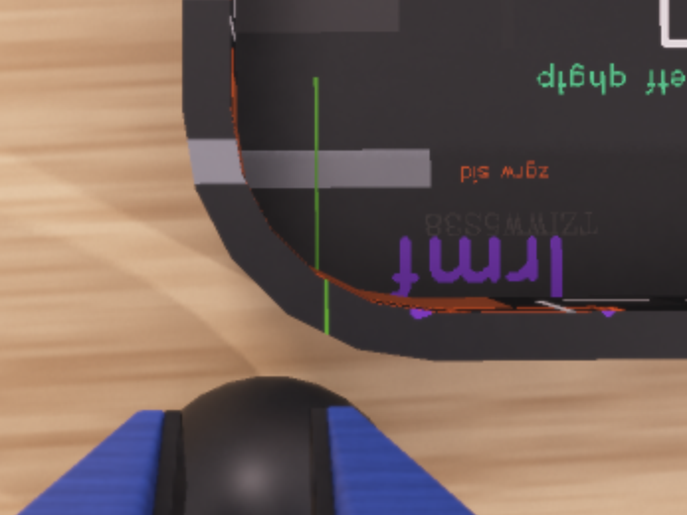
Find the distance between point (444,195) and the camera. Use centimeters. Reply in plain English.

Somewhere near 17.8 centimetres.

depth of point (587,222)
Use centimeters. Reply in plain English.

Maybe 18 centimetres.

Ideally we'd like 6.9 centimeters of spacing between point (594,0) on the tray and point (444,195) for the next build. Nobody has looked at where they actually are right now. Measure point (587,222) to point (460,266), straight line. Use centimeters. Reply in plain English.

~2.3 centimetres

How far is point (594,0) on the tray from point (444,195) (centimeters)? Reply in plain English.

I'd say 4.3 centimetres.

